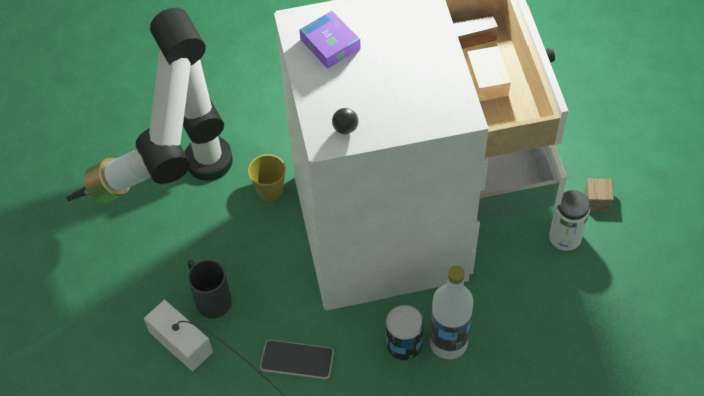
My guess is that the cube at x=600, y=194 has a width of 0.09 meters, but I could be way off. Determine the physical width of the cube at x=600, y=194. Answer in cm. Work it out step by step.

Distance from the camera ≈ 247.9 cm
Endpoints: (585, 195), (613, 195)
Size in pixels = 613 - 585 = 28 px
Focal length ≈ 1160 px
True size = distance from the camera * size in pixels / focal length = 247.9 * 28 / 1160 = 6.0 cm
